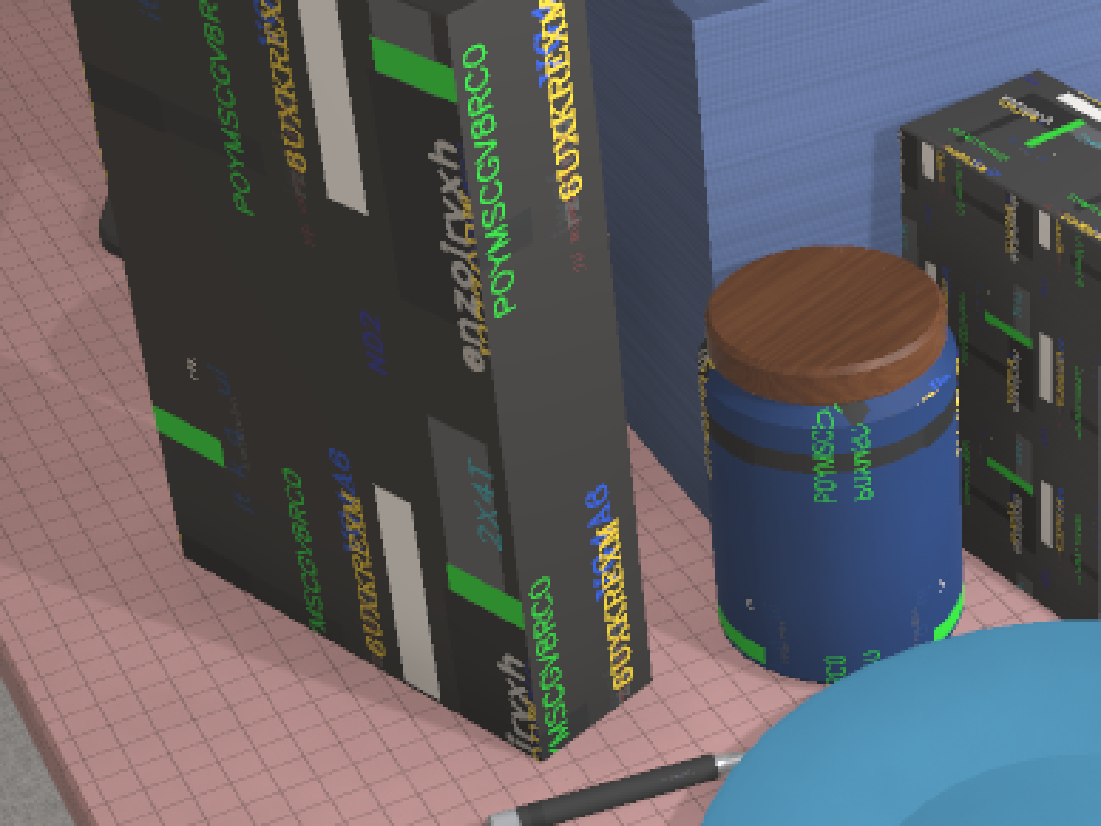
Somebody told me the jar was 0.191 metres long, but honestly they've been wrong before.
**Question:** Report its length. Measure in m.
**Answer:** 0.15

